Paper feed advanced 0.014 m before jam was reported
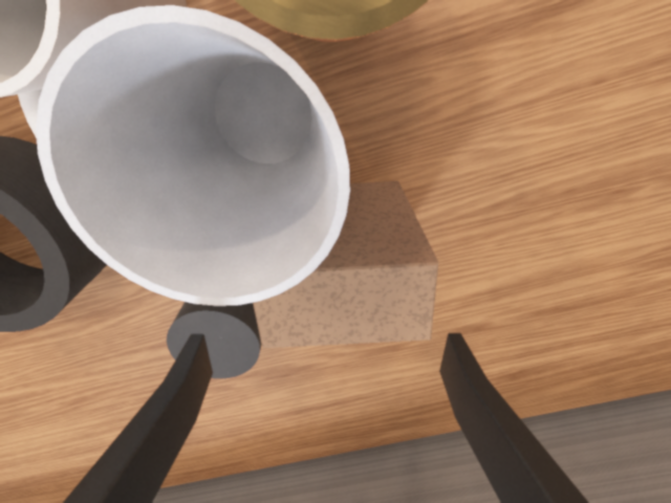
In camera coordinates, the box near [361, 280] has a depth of 0.139 m.
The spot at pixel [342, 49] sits 0.184 m from the camera.
